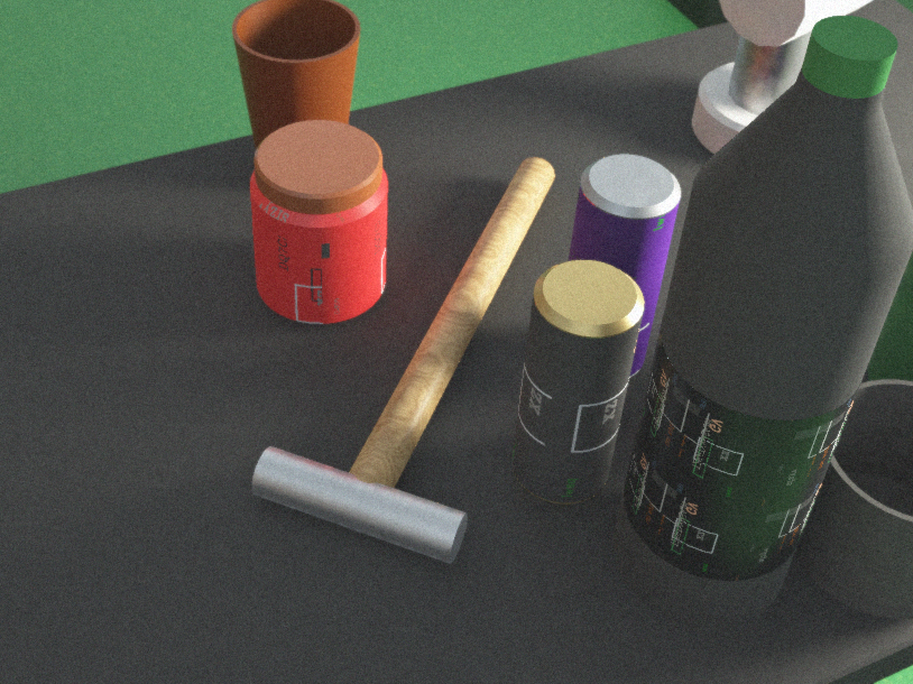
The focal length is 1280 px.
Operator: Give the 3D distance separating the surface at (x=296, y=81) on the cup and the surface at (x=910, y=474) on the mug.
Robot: 422 mm.
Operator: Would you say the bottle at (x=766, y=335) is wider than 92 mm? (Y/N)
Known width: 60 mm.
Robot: N.
